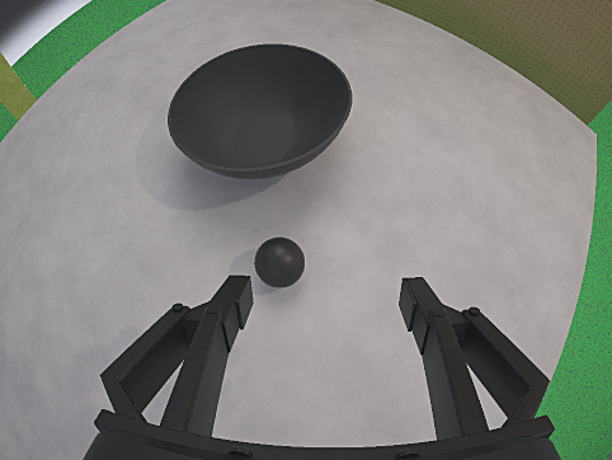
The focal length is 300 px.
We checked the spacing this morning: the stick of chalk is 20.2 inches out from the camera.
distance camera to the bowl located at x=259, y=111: 13.4 inches
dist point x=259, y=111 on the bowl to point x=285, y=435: 13.4 inches
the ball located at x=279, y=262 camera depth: 9.2 inches
